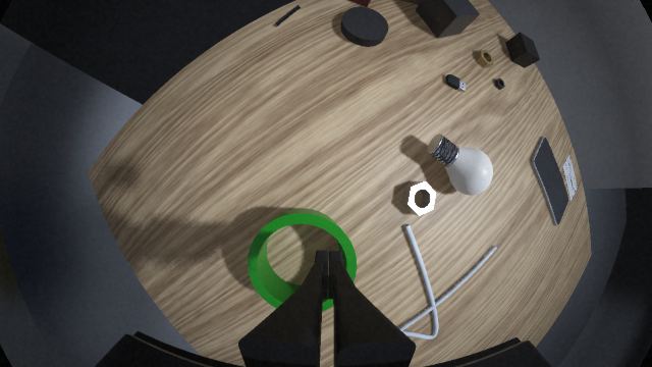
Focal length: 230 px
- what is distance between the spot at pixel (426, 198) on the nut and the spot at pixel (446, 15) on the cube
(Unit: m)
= 0.24
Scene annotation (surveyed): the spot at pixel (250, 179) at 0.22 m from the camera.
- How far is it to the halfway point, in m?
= 0.11
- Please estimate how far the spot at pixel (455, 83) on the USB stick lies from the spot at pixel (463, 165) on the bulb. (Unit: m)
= 0.12
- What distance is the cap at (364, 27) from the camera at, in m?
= 0.22
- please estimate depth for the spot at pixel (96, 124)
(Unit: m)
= 0.87
